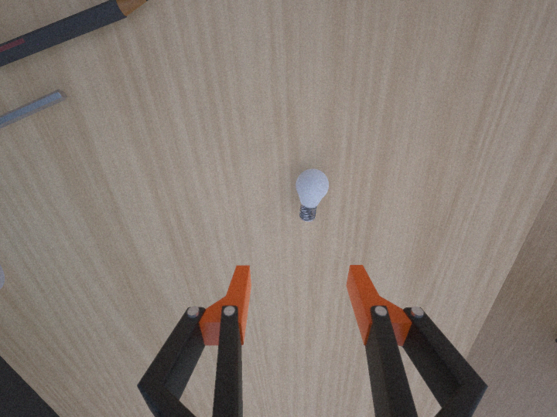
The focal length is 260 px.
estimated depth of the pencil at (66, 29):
15.2 centimetres
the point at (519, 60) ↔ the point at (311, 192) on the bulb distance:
16.8 centimetres
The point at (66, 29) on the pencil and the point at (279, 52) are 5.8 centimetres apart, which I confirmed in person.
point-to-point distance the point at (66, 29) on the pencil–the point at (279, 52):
5.8 centimetres
